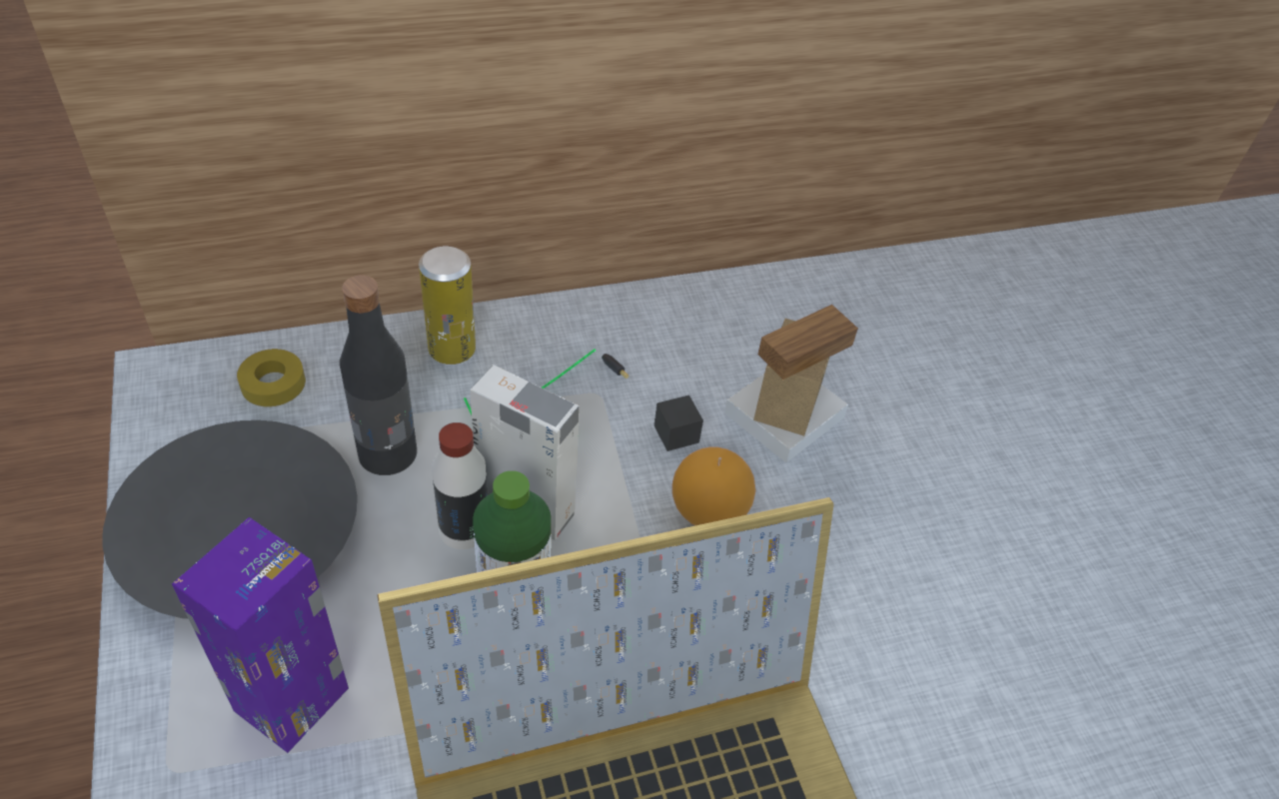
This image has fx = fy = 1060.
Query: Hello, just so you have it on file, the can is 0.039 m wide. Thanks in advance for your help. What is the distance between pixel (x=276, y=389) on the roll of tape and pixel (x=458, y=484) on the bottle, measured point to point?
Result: Around 0.222 m.
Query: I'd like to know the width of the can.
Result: 0.039 m.
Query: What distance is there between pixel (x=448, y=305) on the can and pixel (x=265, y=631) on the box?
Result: Around 0.339 m.
